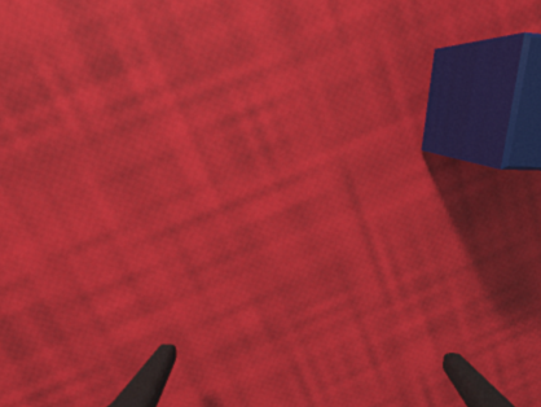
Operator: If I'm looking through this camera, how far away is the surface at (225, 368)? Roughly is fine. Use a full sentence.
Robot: Relative to the camera, the surface at (225, 368) sits at a depth of 14 centimeters.
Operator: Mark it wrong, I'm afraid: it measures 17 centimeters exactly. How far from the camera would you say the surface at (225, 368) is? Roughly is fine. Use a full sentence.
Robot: The camera sees the surface at (225, 368) at a depth of 17 centimeters.
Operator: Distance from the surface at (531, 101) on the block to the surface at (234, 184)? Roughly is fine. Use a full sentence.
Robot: Between the surface at (531, 101) on the block and the surface at (234, 184), the distance is 9 centimeters.
